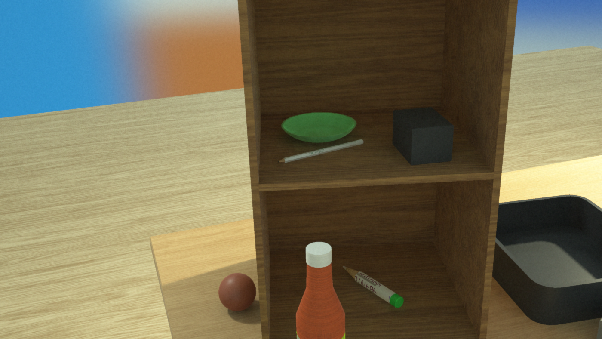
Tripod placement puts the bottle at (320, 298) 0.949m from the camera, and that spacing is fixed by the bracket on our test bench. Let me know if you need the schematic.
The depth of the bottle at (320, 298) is 0.949m.
